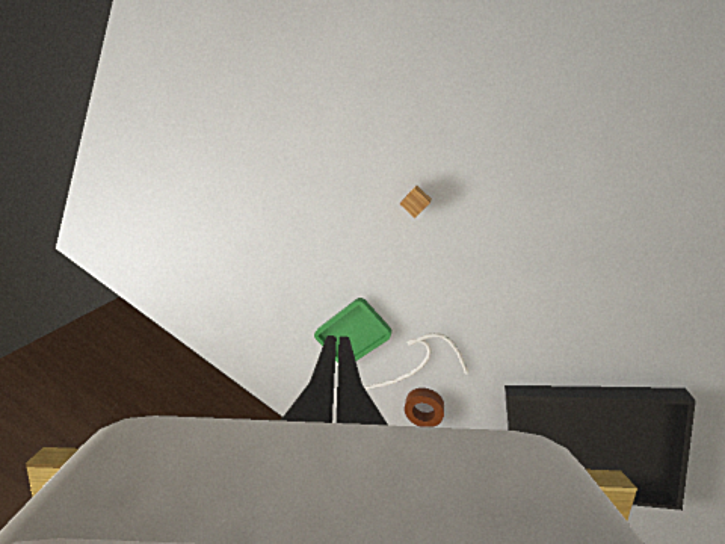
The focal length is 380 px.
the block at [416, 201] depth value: 43.3 cm
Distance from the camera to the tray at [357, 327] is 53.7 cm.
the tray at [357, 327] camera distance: 53.7 cm
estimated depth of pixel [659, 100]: 37.3 cm
